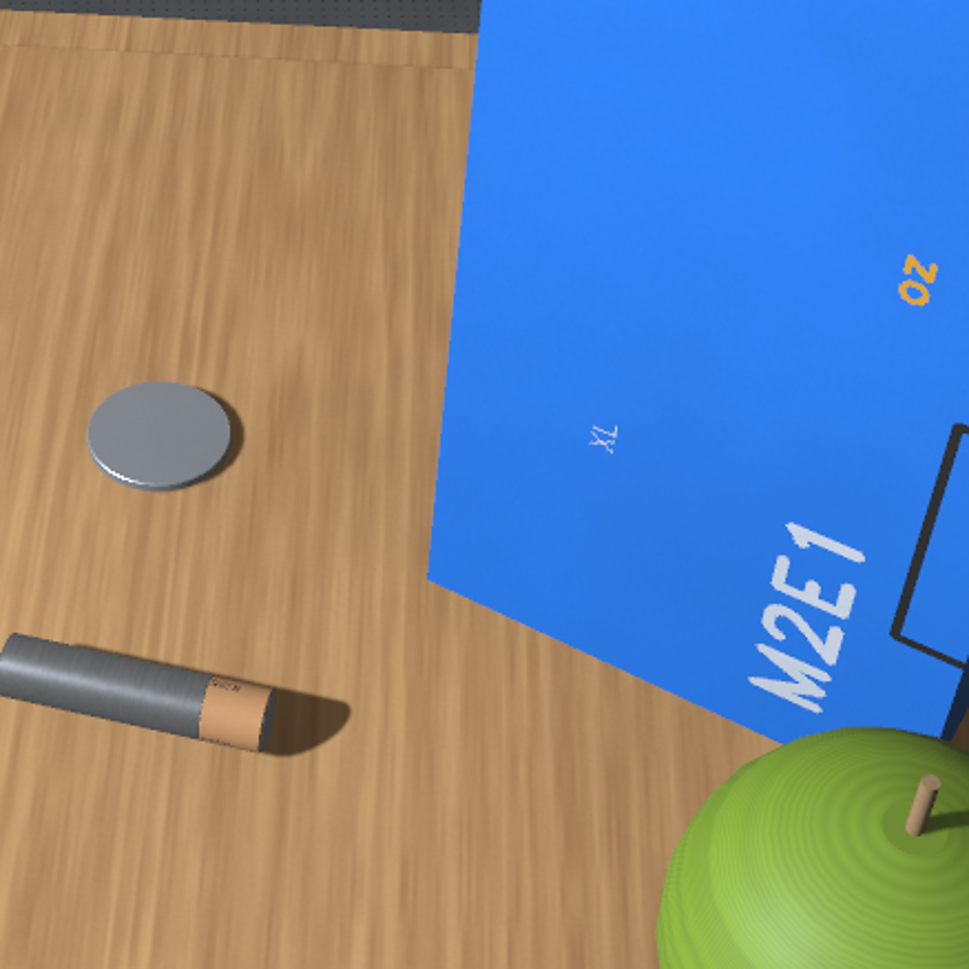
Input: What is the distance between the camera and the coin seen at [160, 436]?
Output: Approximately 0.451 m.
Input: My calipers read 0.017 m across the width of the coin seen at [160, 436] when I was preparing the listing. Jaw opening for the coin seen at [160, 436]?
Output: Using the given value, 0.017 m.
